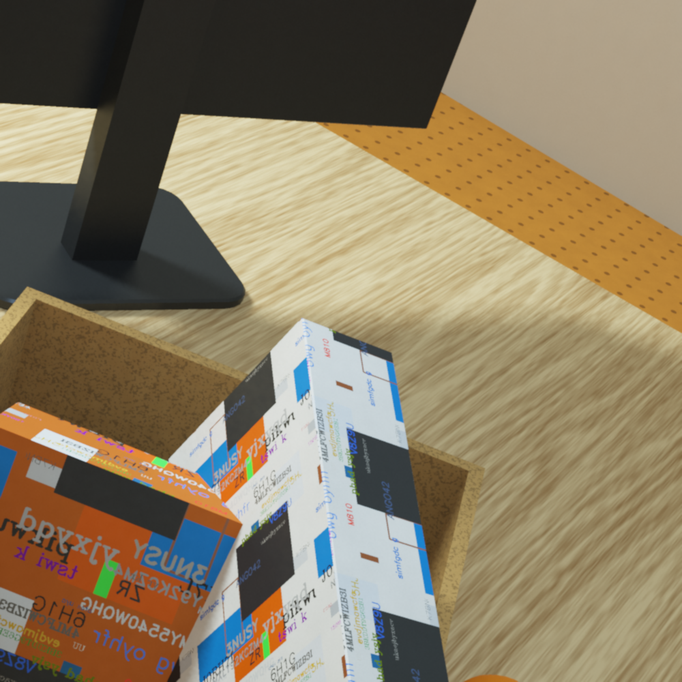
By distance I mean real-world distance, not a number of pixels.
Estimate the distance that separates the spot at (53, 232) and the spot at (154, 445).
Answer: Around 31.4 centimeters.
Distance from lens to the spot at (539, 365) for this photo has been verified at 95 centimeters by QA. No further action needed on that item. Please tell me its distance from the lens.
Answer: 95 centimeters.
